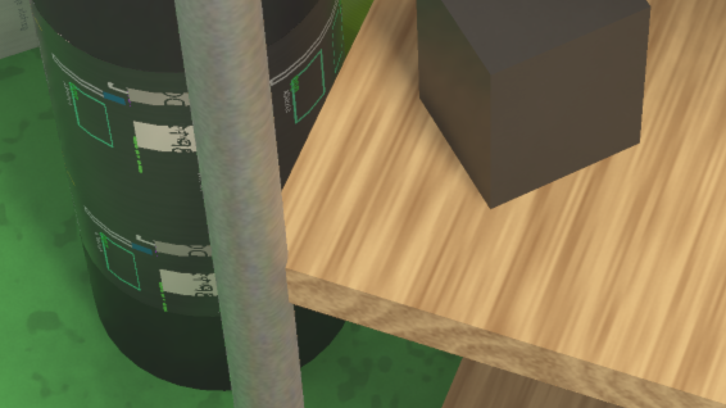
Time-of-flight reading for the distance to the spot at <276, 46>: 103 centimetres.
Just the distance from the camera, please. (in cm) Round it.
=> The depth is 103 centimetres.
